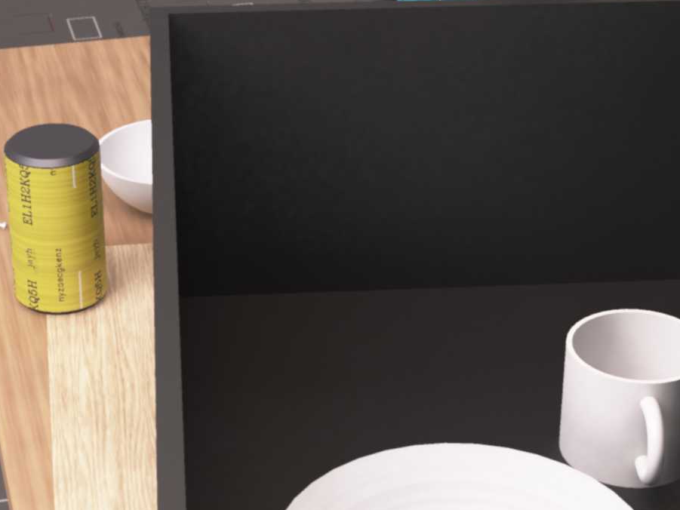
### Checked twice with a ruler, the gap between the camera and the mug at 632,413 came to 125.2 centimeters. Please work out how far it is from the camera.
125.2 centimeters

